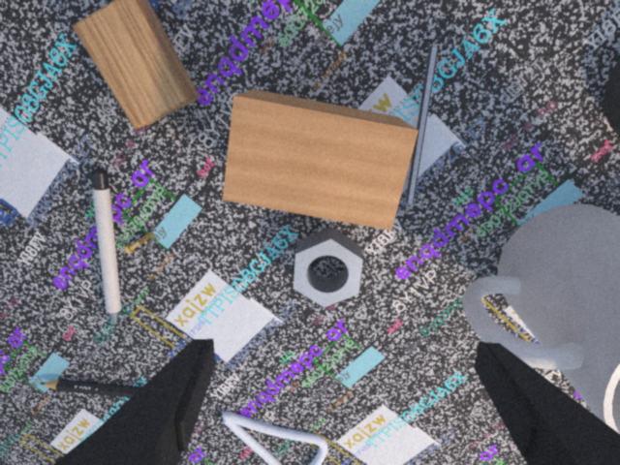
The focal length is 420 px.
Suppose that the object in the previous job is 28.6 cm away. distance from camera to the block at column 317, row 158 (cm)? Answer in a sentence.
The depth of the block at column 317, row 158 is 18.8 cm.
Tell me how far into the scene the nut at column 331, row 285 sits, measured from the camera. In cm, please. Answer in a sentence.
The distance between the lens and the nut at column 331, row 285 is 25.8 cm.
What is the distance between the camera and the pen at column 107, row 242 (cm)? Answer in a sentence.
Seen from the camera, the pen at column 107, row 242 lies at a depth of 25.6 cm.
